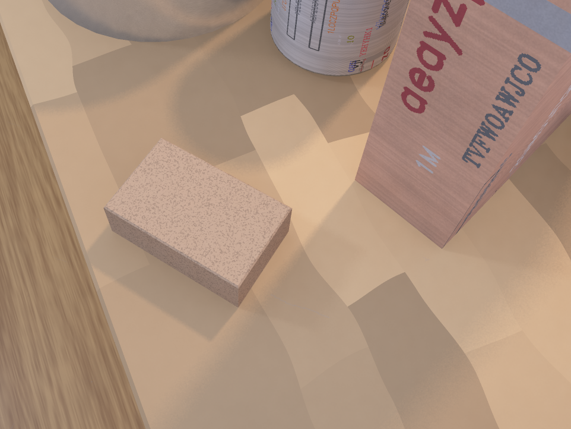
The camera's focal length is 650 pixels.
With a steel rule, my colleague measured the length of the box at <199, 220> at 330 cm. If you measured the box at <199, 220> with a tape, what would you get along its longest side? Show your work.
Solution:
330 cm can't be right, so I'll go by the picture.
Depth ≈ 30.1 cm
Opposite edges: (130, 175), (269, 260)
Size in the image = √((269 - 130)² + (260 - 175)²) = 163 px
Physical size = depth · size in the image / focal length = 30.1 · 163 / 650 = 7.5 cm
